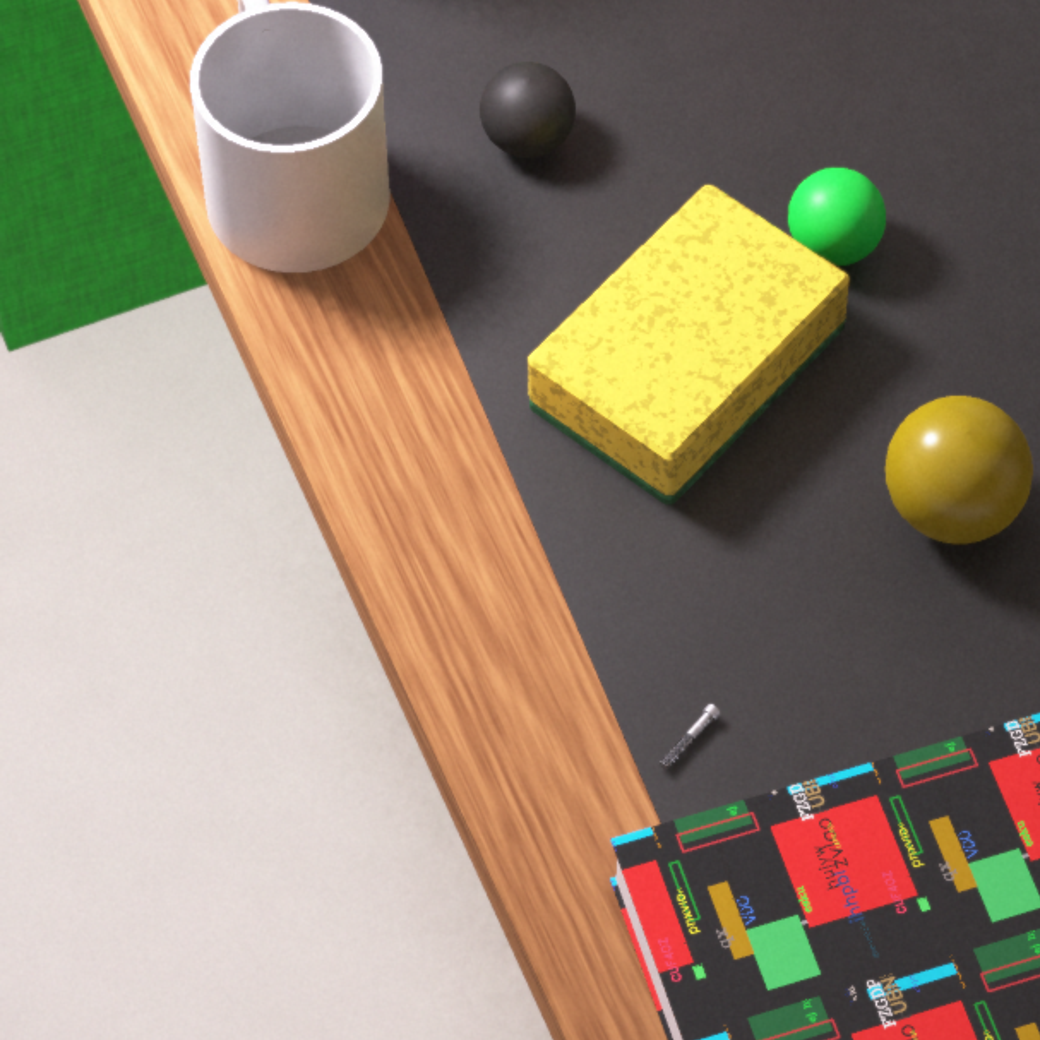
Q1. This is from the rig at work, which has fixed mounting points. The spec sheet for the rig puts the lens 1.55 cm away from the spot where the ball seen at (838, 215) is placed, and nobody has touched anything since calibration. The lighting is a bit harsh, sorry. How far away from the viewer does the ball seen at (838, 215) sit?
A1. About 1.55 metres, going by the photo. Is 1.55 cm a typo?

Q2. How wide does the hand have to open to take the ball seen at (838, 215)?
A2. About 0.04 metres.

